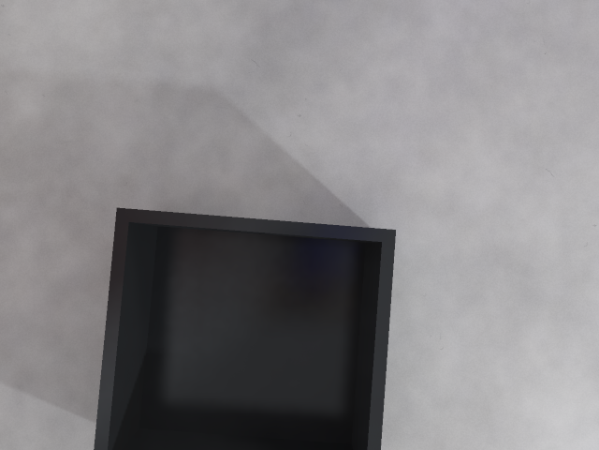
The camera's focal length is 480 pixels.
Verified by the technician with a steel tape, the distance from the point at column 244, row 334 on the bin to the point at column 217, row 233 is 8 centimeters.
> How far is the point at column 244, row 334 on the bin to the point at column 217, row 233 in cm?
Straight line: 8 centimeters.
